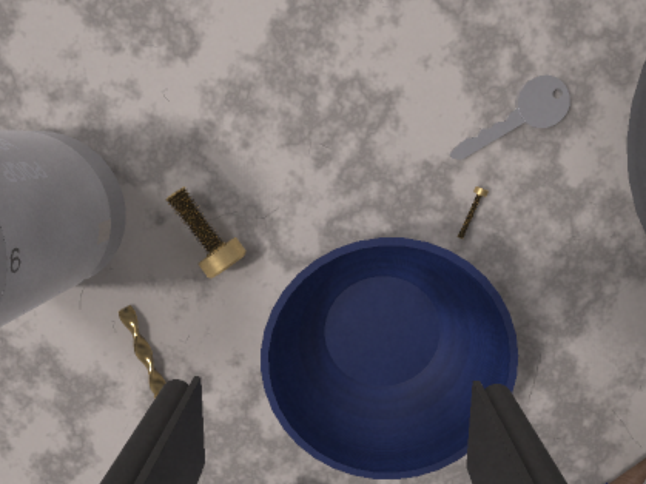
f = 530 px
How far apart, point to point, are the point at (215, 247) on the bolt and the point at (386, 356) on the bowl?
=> 88 mm
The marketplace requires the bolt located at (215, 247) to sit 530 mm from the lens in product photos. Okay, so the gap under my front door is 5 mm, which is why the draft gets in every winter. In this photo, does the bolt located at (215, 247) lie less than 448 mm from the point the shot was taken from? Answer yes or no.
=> yes
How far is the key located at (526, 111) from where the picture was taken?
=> 209 mm
